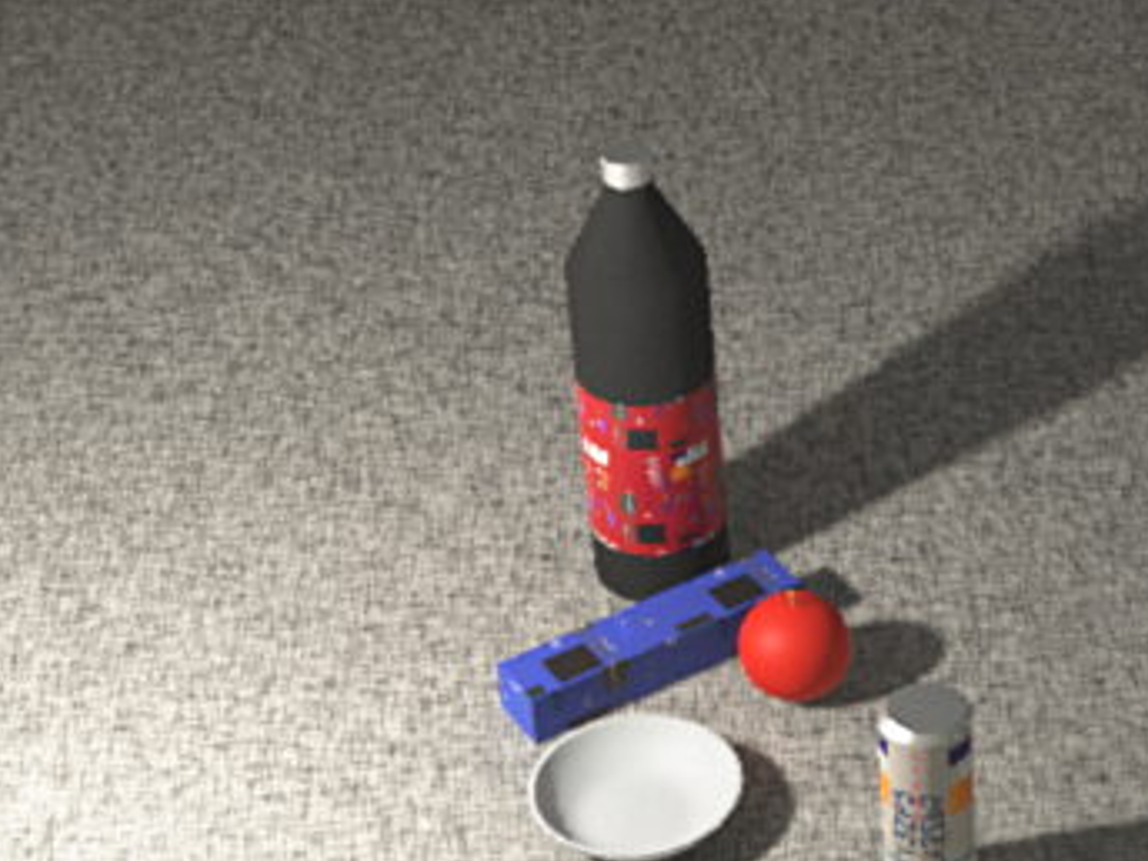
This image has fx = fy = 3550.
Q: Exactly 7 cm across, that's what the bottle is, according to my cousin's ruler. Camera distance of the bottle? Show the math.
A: Real size = 7.0 cm (given)
Endpoints: (574, 377), (714, 363)
Apparent size = sqrt((714 - 574)^2 + (377 - 363)^2) = 141 px
Distance = focal length * real size / apparent size = 3550 * 7.0 / 141 = 176.2 cm
